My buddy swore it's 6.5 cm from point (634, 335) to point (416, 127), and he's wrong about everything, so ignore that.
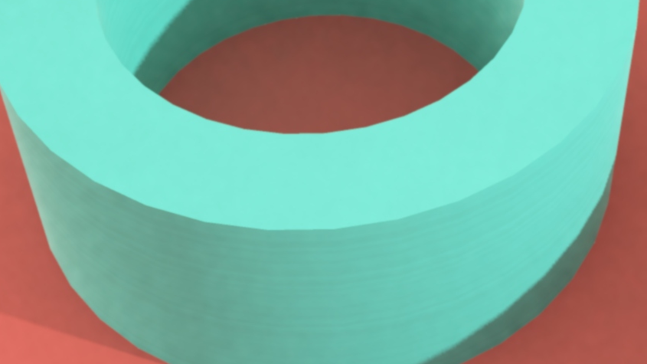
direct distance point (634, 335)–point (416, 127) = 6.3 cm
